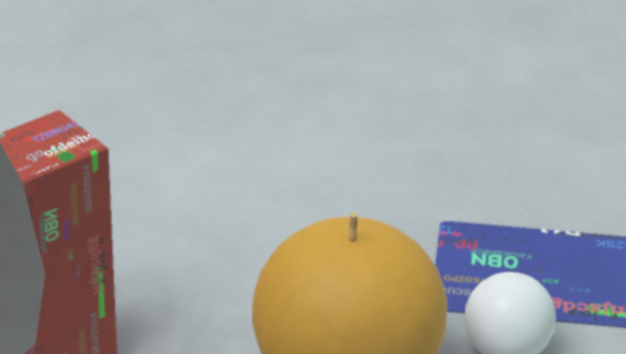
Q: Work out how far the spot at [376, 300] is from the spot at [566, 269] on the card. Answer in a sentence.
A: Taking depth into account, the spot at [566, 269] on the card and the spot at [376, 300] are 12.3 cm apart.
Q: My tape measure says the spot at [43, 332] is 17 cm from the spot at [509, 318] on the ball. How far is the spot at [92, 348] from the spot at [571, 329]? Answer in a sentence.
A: The spot at [92, 348] and the spot at [571, 329] are 18.5 cm apart.
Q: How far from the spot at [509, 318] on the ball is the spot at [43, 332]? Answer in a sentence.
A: From the spot at [509, 318] on the ball to the spot at [43, 332] it is 17 cm.
